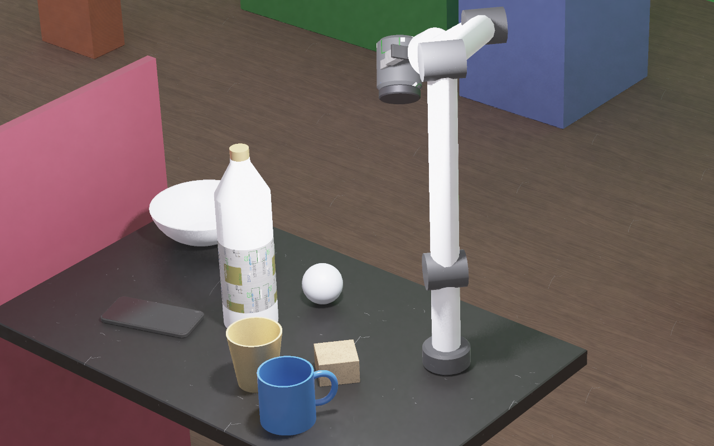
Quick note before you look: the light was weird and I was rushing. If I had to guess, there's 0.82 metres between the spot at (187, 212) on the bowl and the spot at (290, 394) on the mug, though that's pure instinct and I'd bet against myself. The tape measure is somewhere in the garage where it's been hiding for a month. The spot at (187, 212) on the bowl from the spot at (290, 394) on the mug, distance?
Approximately 0.69 metres
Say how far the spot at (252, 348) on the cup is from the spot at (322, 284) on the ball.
Approximately 0.27 metres
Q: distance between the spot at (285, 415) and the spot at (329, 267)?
Approximately 0.38 metres
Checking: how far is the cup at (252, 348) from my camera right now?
Approximately 3.05 metres
